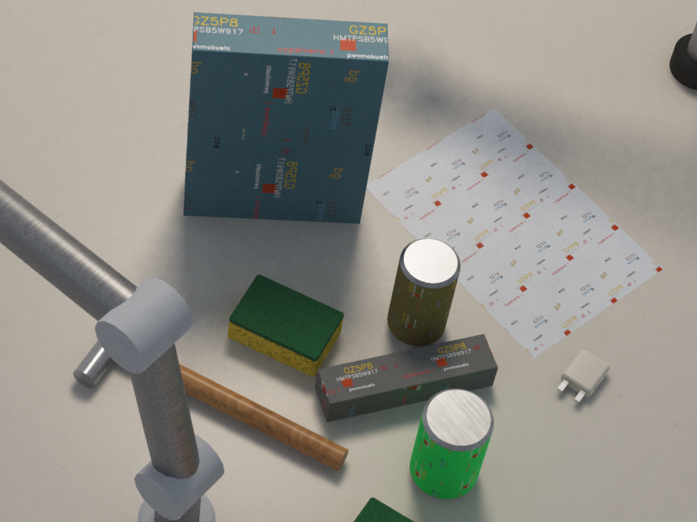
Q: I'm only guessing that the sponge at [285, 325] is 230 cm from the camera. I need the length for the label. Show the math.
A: Depth ≈ 207.1 cm
Opposite edges: (239, 303), (332, 346)
Size in pixels = √((332 - 239)² + (346 - 303)²) = 102 px
Focal length ≈ 1900 px
Physical size = depth × size in pixels / focal length = 207.1 × 102 / 1900 = 11.1 cm
